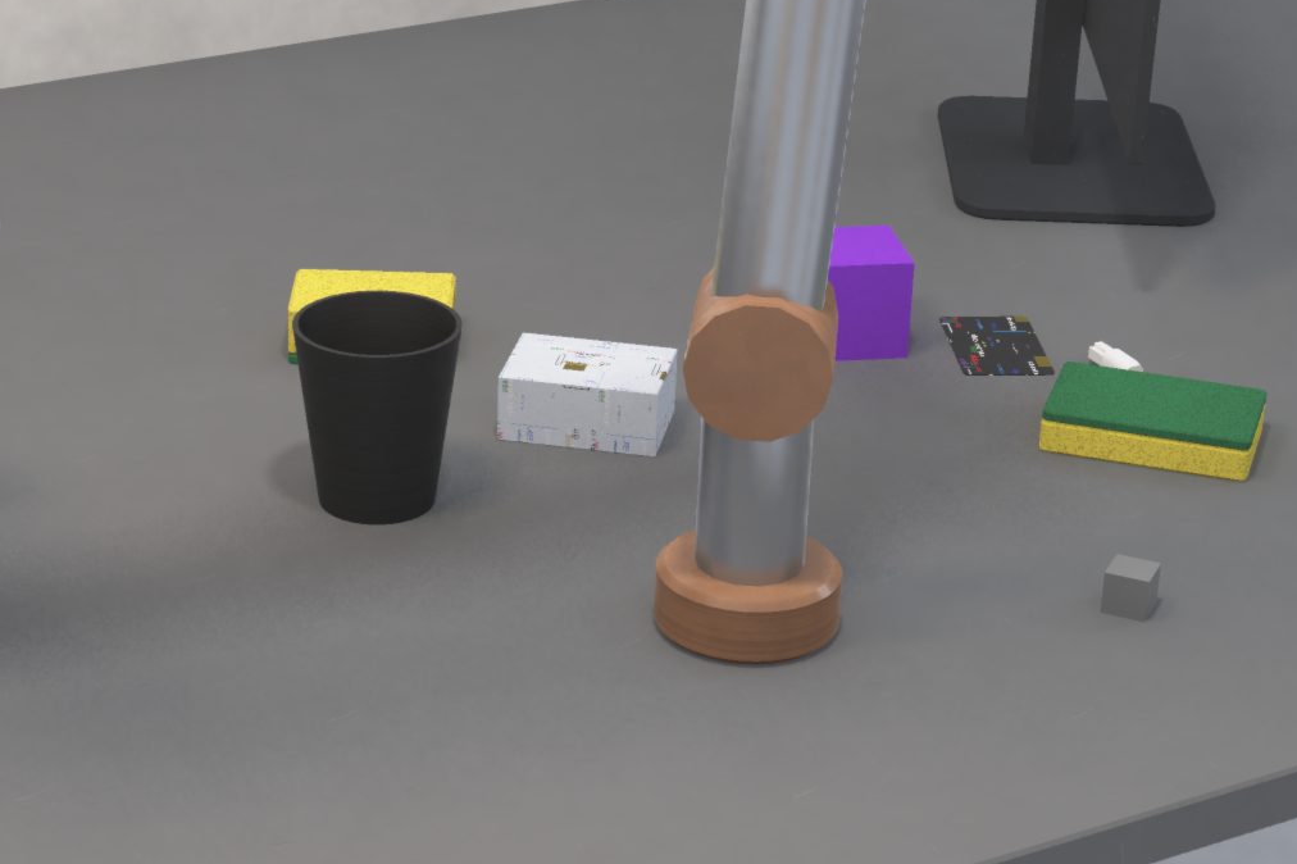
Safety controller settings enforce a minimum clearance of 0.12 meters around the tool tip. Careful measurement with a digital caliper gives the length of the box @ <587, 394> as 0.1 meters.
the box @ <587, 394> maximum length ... 0.1 meters.
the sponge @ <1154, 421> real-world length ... 0.12 meters.
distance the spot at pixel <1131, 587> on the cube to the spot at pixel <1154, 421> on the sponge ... 0.19 meters.
